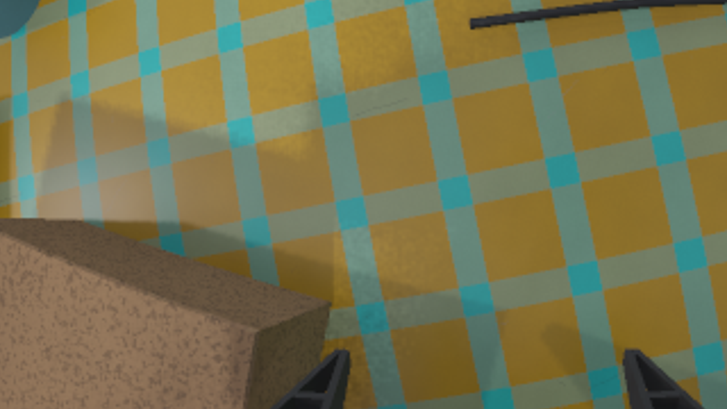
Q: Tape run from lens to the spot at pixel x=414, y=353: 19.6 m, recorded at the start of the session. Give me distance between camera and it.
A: Roughly 19.6 centimeters. The 19.6 m figure must have the wrong number or unit.
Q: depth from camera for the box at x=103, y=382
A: About 16.1 centimeters.
